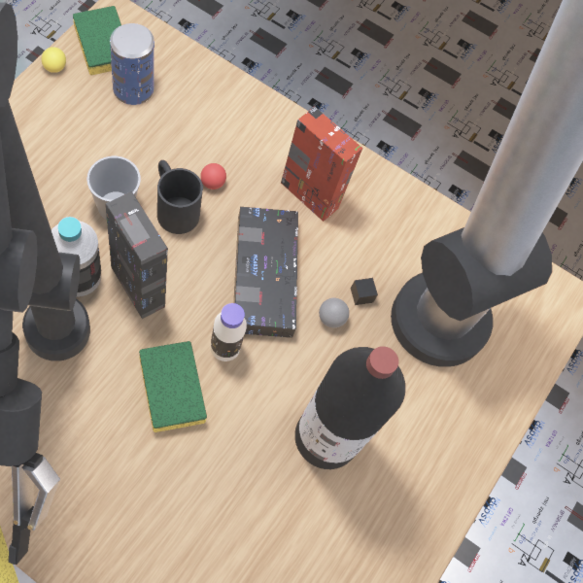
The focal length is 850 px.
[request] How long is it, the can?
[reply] Roughly 12.8 cm.
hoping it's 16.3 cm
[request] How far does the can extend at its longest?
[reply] It comes to about 12.8 cm.
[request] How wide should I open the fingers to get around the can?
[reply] It measures about 6.3 cm.
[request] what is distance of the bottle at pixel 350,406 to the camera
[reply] 92.6 cm from the camera.
